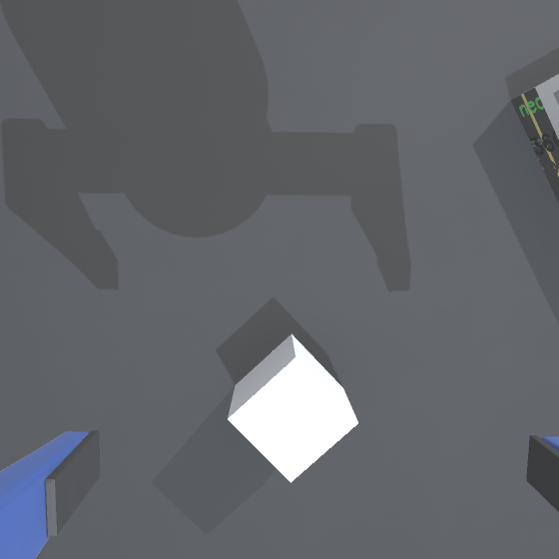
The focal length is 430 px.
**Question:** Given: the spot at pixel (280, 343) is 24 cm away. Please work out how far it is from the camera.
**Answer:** 24 cm

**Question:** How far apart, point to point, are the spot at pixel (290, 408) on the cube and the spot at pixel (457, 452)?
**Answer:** 11.8 cm

